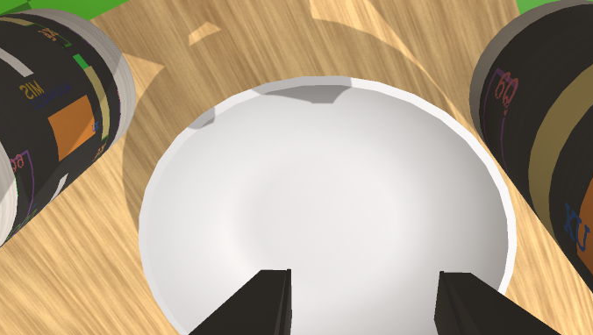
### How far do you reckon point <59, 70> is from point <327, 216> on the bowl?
0.112 m

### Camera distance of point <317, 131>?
0.191 m

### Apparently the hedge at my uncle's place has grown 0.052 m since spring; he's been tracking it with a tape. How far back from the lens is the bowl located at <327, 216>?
0.208 m

